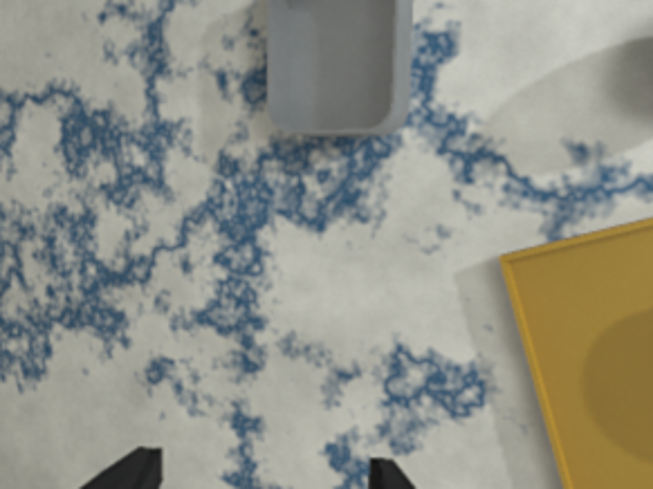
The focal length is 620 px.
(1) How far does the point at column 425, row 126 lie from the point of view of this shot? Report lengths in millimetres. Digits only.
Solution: 394
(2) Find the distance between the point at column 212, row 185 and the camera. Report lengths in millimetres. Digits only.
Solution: 465
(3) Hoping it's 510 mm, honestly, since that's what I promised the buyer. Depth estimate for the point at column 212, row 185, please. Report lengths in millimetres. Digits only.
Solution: 465
